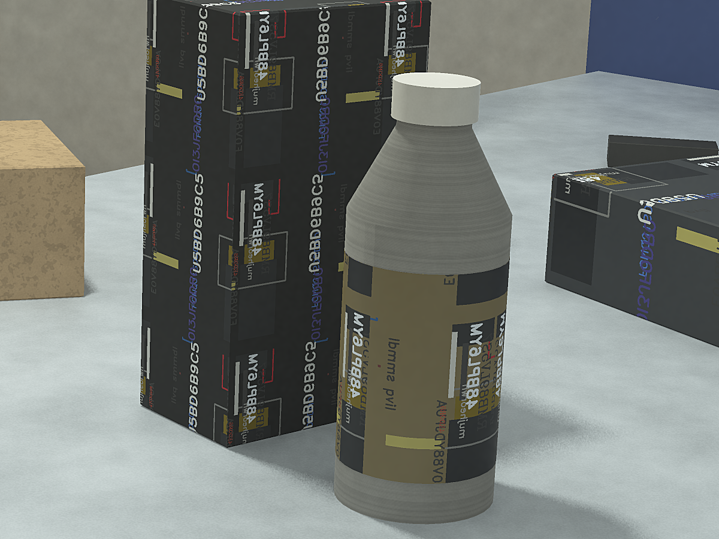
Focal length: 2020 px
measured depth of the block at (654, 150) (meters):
1.283
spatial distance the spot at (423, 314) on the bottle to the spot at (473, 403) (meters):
0.039
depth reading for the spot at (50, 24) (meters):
4.902
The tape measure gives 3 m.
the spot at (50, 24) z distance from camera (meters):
3
